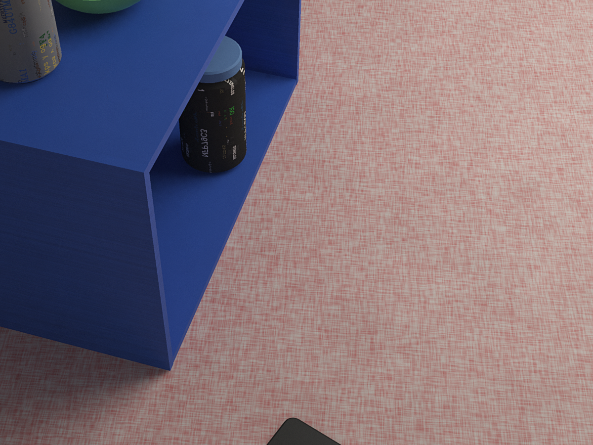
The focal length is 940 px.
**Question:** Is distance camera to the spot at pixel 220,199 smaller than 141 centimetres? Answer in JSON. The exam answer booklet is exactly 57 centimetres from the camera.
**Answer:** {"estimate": true}

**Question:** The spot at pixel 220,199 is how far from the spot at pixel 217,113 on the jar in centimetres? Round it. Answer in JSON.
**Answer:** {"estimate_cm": 10}

